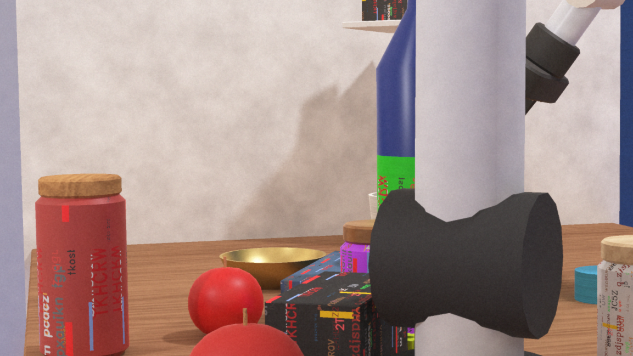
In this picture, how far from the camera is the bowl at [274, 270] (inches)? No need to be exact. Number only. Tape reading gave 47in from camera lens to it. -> 47
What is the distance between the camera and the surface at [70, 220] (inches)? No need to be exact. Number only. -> 35
